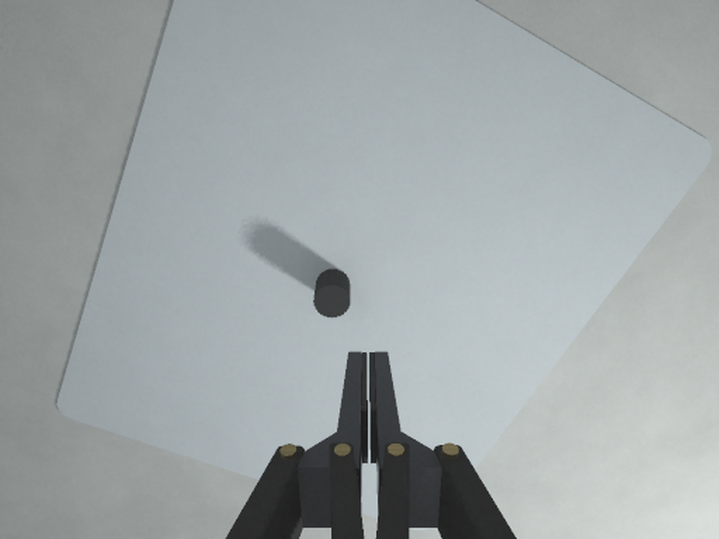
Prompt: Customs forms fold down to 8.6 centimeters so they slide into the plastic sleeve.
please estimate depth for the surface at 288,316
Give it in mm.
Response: 282 millimeters.

